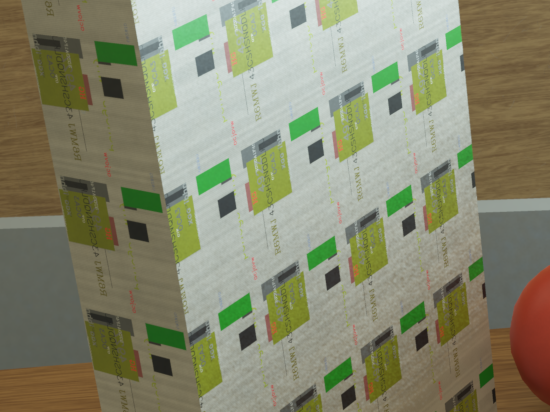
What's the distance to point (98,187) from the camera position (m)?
0.621 metres or so.

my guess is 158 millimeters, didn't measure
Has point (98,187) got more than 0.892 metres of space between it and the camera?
no

